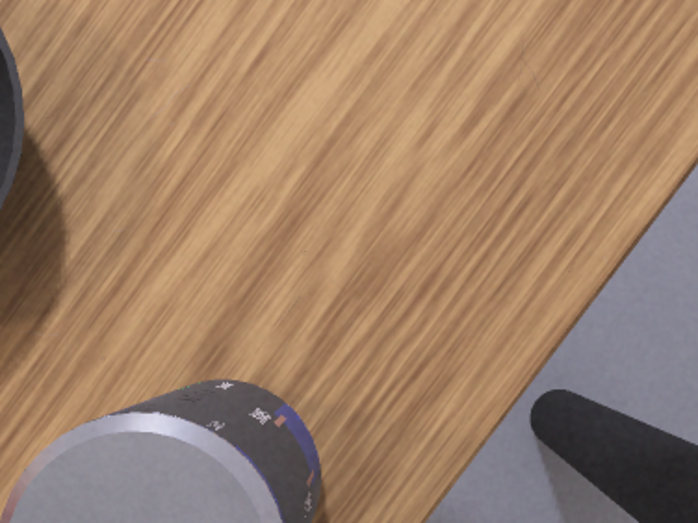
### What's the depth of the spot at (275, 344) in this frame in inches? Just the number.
12

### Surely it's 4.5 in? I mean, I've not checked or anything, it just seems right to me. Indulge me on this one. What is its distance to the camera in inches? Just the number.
12

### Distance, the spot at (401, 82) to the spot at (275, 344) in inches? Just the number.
4.3

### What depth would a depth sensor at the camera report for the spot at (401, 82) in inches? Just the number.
12.2

